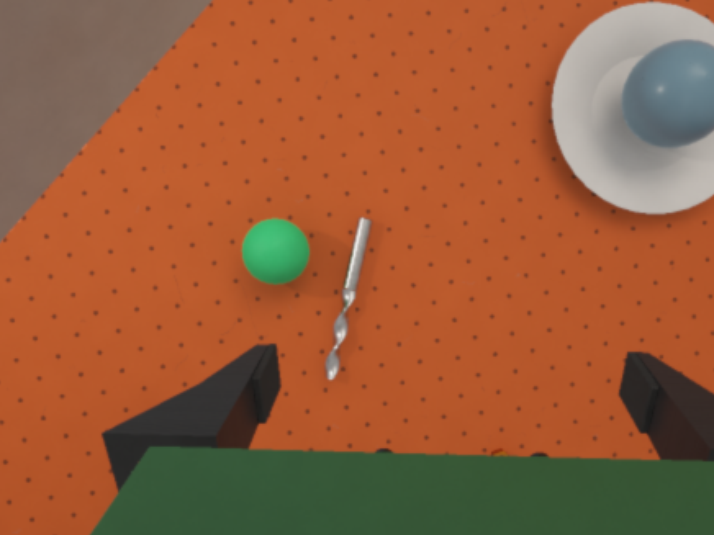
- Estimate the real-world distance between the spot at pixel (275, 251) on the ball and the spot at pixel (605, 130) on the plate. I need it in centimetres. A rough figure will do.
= 24
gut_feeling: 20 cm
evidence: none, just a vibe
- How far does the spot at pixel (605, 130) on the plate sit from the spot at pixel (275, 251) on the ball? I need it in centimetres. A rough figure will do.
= 24
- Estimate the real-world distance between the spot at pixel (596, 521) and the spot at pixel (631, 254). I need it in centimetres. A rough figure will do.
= 32
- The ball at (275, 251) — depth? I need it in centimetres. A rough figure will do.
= 33
